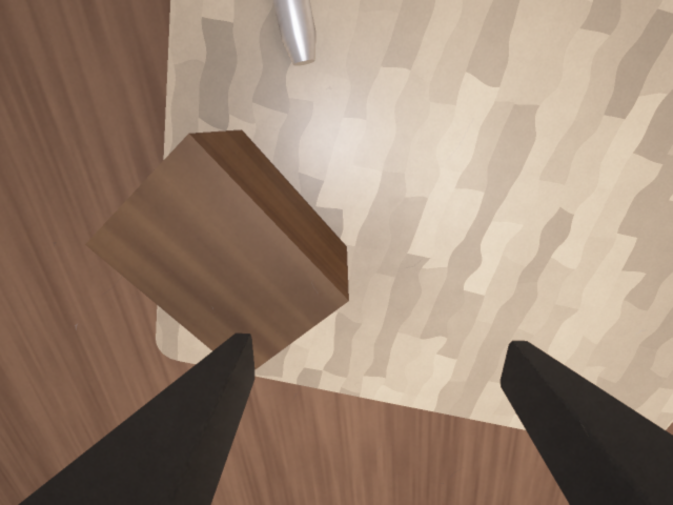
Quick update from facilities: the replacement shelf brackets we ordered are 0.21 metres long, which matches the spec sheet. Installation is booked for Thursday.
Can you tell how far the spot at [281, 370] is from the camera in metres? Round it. 0.15 metres
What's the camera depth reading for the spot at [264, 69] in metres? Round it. 0.11 metres
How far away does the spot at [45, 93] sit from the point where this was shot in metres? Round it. 0.11 metres
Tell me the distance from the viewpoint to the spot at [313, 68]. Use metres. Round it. 0.11 metres
